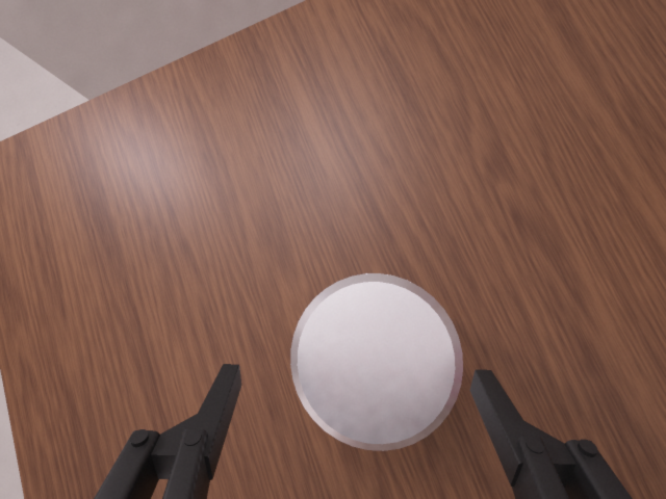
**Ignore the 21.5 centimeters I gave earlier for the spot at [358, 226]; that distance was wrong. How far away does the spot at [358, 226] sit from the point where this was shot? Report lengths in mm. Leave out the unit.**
274

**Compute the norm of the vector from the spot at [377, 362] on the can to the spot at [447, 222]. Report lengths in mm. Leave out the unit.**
148

